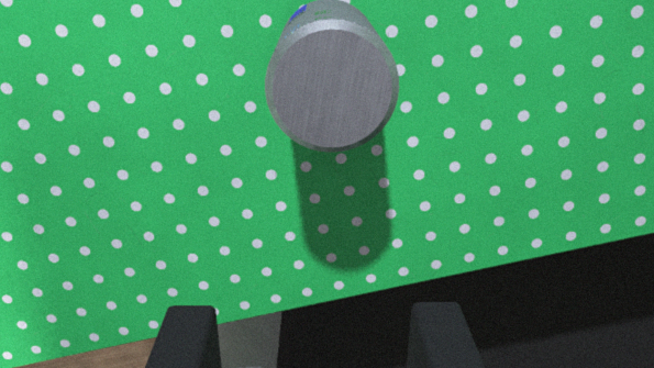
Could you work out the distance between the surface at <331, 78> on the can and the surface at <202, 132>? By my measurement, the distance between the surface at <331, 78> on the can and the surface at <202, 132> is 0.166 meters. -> 0.166 meters
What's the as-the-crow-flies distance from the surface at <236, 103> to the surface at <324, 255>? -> 0.14 meters
